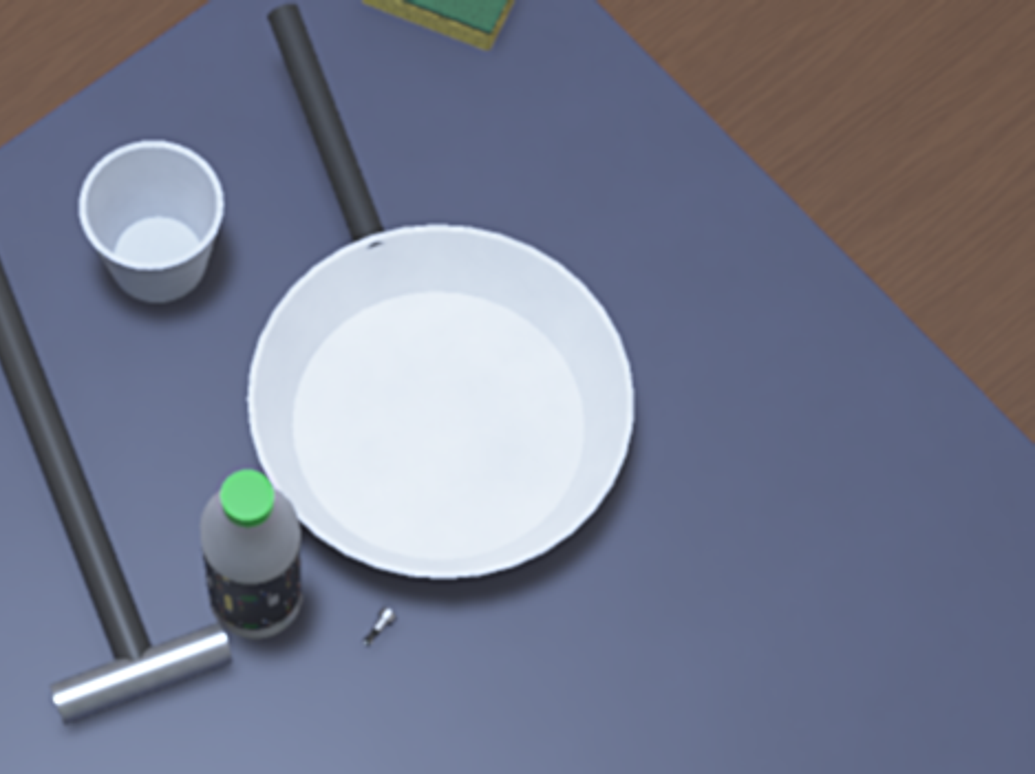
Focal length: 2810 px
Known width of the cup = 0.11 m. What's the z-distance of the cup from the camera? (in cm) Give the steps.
Real span = 11.0 cm (your figure)
Endpoints: (82, 198), (213, 239)
Apparent span = √((213 - 82)² + (239 - 198)²) = 137 px
Depth = focal length · real span / apparent span = 2810 · 11.0 / 137 = 225.6 cm
